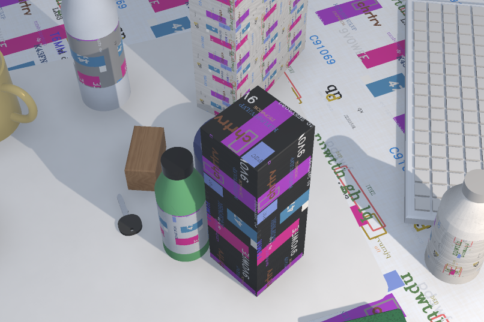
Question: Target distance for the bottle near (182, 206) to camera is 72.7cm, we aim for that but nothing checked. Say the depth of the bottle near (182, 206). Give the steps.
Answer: True size ≈ 4.7 cm
Edge pixels: (157, 206), (205, 202)
Apparent size = √((205 − 157)² + (206 − 202)²) = 48 px
Focal length ≈ 820 px
Depth = focal length × true size / apparent size = 820 × 4.7 / 48 = 80.3 cm
